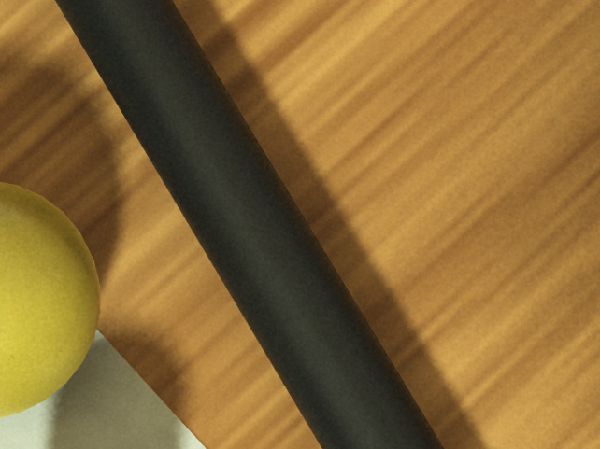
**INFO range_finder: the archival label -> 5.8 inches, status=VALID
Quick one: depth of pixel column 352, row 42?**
Approx. 26.9 inches

